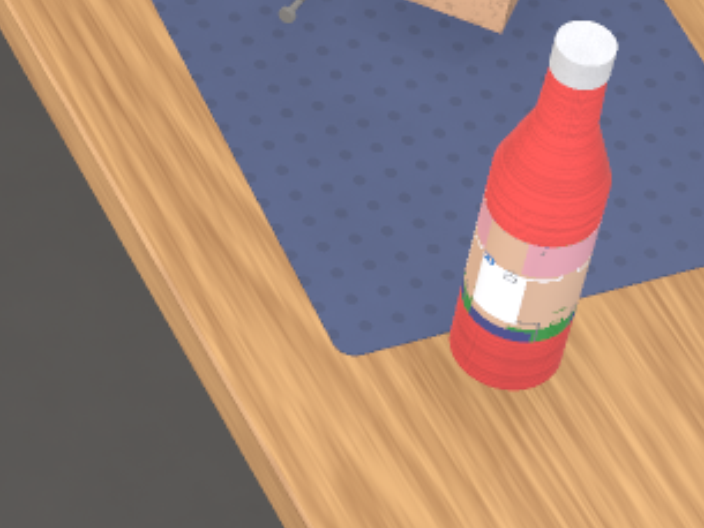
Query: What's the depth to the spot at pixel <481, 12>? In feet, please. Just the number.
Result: 7
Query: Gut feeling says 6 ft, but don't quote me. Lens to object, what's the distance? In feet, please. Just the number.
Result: 7
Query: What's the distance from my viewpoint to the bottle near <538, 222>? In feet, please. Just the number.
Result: 6
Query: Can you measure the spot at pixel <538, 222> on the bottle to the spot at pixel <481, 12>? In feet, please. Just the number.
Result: 1
